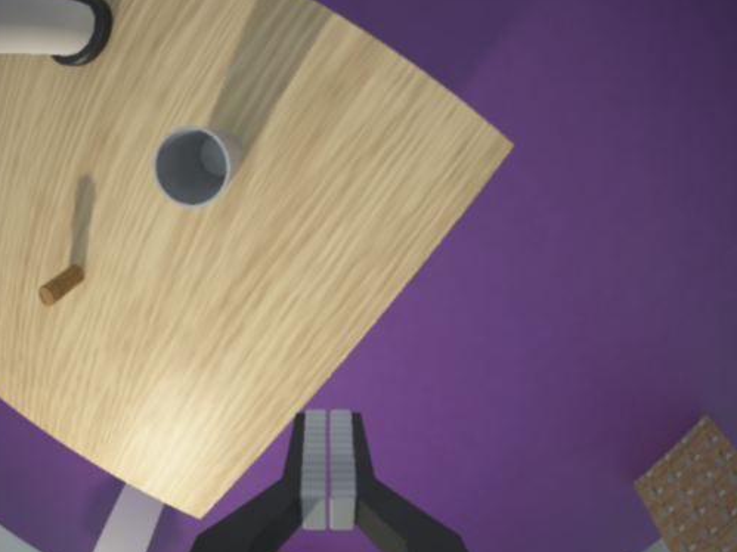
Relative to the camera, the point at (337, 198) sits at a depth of 42 cm.
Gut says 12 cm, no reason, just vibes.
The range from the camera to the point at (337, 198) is 42 cm.
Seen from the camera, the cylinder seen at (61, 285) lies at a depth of 39 cm.
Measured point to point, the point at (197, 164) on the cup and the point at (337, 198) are 15 cm apart.
